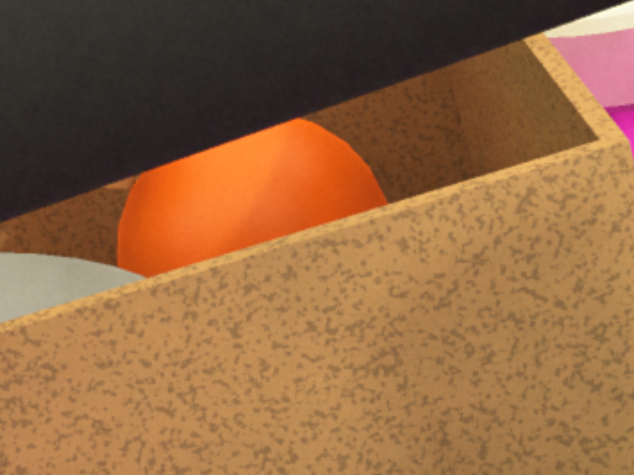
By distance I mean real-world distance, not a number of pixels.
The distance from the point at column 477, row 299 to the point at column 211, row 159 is 17.8 centimetres.
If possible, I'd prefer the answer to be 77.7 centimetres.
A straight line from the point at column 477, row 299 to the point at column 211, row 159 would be 17.8 centimetres long.
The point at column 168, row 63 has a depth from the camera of 37.5 centimetres.
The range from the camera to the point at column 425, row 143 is 85.7 centimetres.
